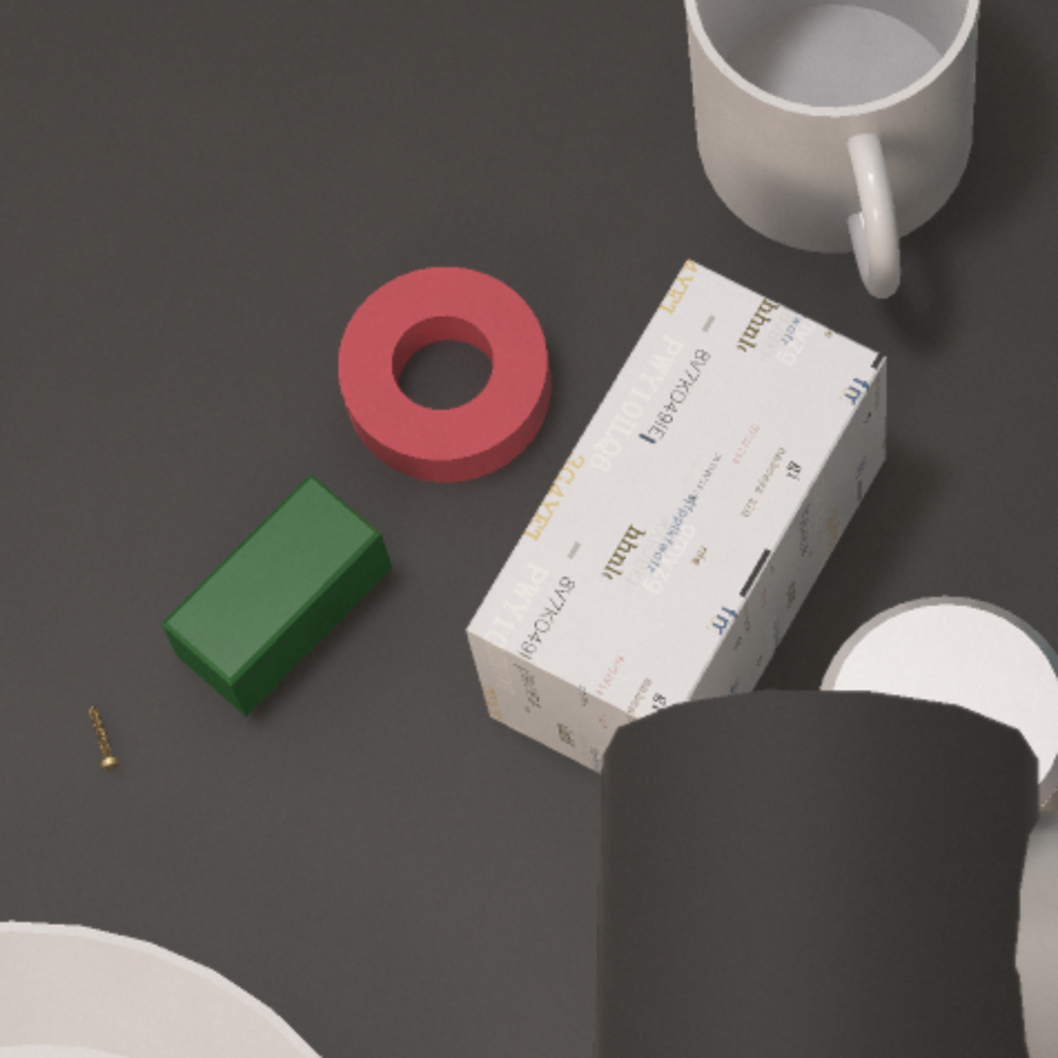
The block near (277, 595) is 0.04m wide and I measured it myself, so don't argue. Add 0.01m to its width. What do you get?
0.05m
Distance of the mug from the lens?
1.33m
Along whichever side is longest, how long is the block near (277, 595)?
0.07m
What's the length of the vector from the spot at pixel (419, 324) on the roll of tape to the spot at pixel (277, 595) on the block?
0.11m
